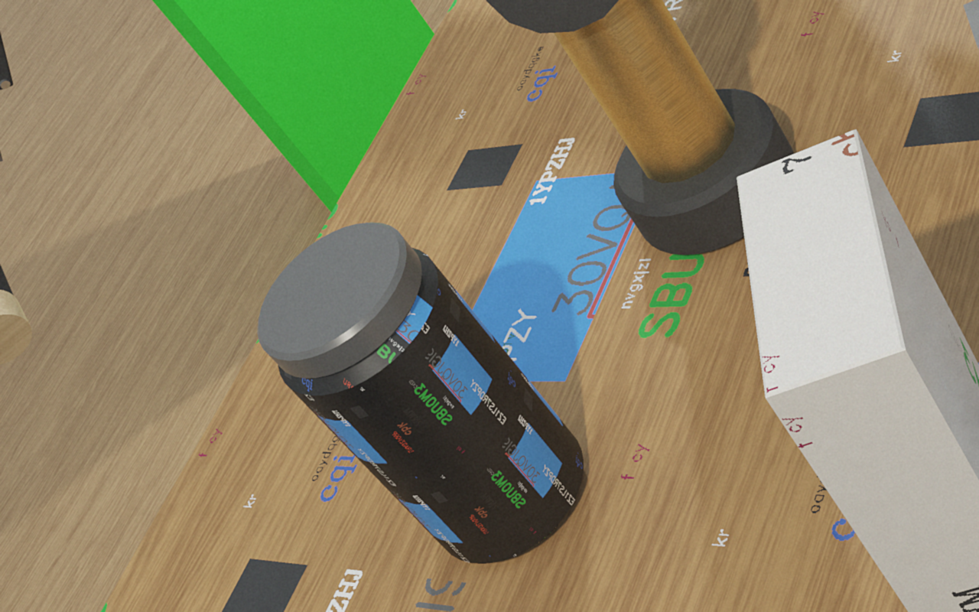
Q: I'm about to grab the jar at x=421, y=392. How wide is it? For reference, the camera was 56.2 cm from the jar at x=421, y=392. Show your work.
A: Distance from the camera: about 56.2 cm (your figure)
Edge pixels: (356, 457), (490, 332)
Apparent size = sqrt((490 - 356)^2 + (457 - 332)^2) = 183 px
Focal length: about 1560 px
Real size = distance from the camera * apparent size / focal length = 56.2 * 183 / 1560 = 6.6 cm
